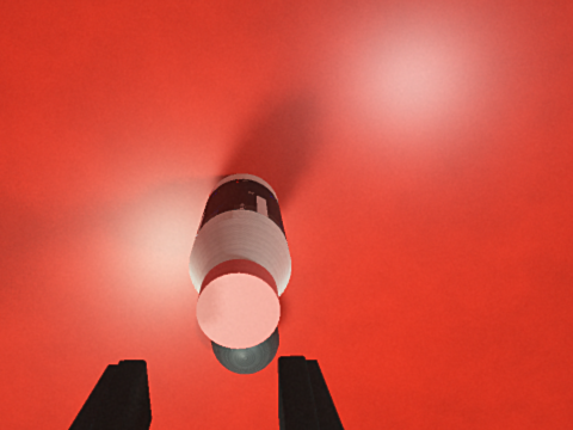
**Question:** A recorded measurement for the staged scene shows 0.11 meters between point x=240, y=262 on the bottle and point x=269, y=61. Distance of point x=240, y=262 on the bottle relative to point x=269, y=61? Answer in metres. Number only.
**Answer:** 0.11

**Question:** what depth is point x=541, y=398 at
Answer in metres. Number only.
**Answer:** 0.273

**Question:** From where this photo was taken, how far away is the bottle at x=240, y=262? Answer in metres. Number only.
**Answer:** 0.135

